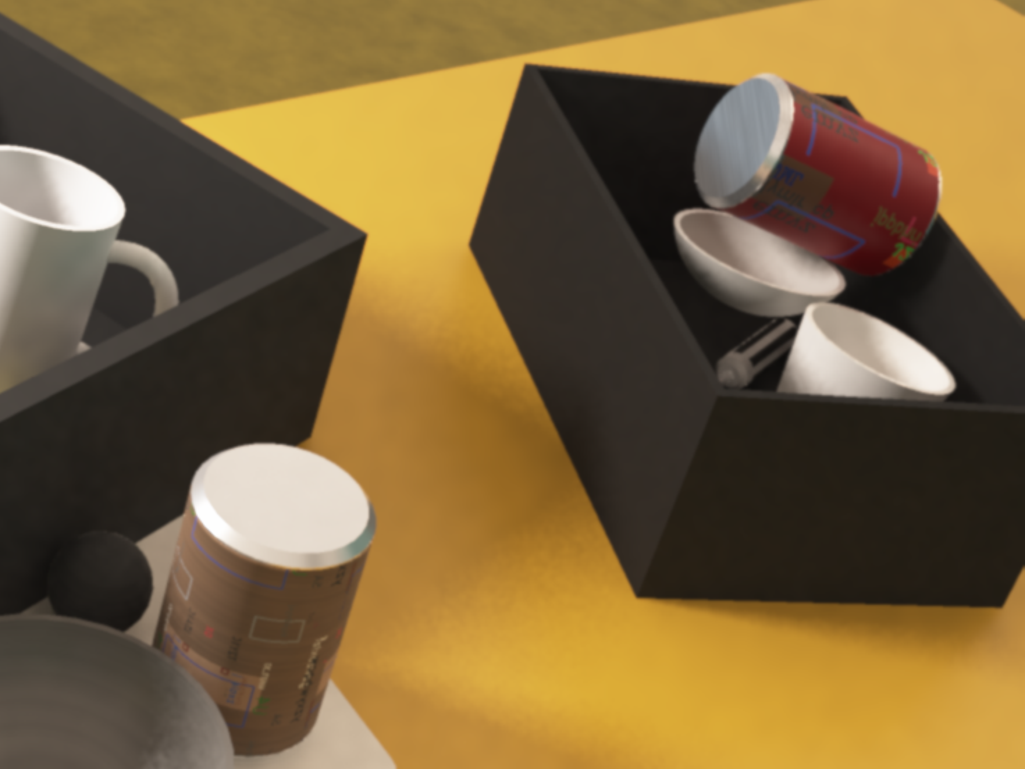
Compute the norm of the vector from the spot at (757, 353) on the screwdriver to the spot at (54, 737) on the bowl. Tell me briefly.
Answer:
Around 19.6 in.
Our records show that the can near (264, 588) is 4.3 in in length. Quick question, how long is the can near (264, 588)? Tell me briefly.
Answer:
4.3 in end to end.
